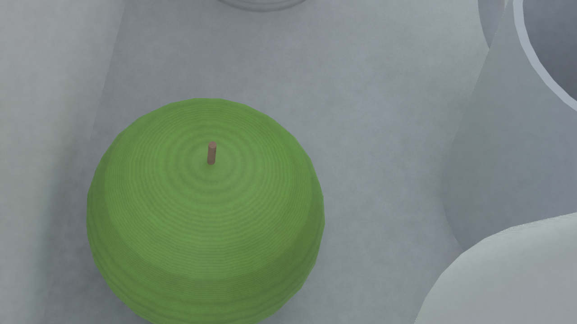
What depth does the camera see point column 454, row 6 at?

0.552 m

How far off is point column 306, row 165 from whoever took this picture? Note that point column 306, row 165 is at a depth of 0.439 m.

0.439 m

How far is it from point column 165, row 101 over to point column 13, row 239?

0.141 m

